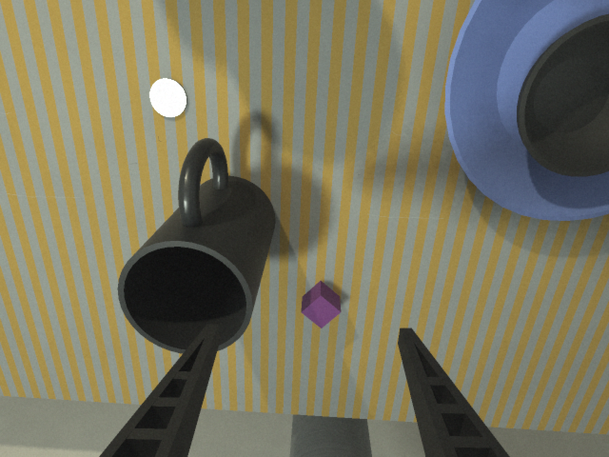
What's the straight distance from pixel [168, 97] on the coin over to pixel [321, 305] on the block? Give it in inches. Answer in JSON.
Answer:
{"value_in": 7.1}
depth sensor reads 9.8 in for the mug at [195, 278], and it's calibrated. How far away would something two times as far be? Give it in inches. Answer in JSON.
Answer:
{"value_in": 19.6}
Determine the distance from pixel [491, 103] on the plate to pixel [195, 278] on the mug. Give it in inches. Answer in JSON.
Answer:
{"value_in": 8.5}
